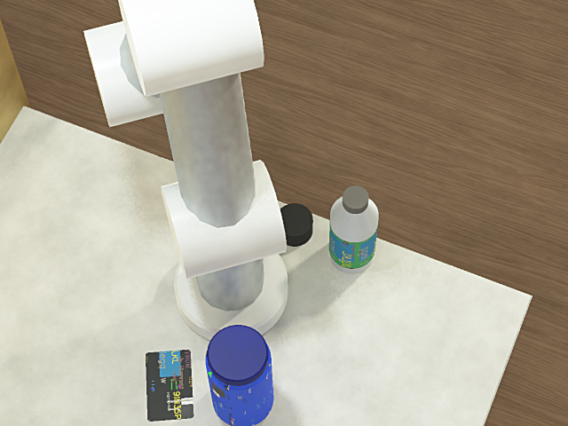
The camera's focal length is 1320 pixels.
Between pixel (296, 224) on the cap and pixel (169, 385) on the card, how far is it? 0.25 m
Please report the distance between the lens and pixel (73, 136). 1.72 m
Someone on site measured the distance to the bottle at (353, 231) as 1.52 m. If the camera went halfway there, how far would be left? 0.76 m
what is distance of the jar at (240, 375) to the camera 1.4 m
